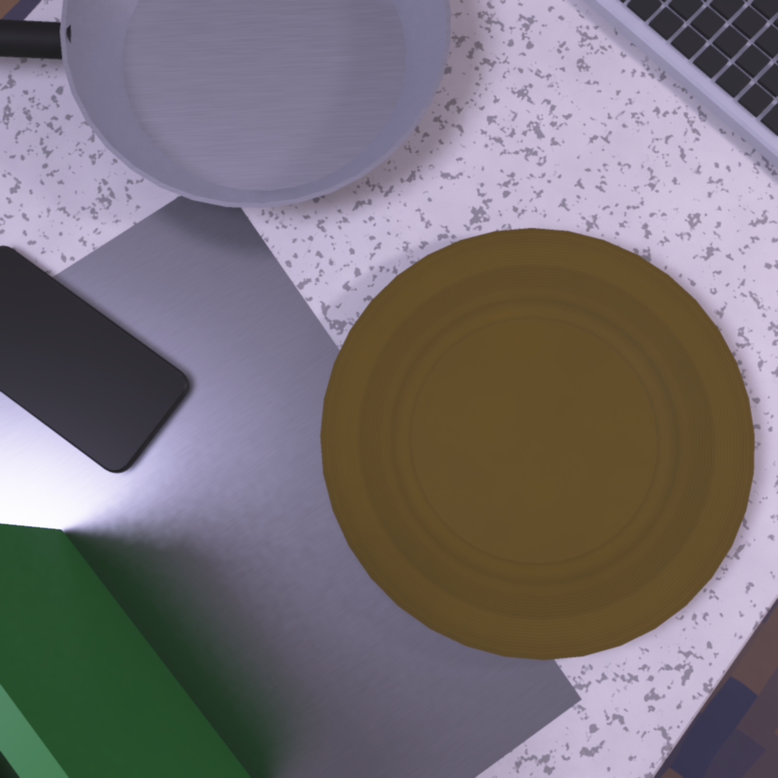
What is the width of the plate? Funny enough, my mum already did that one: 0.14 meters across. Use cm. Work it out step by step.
Actual span ~ 14.0 cm (as stated)
Answer: 14.0 cm
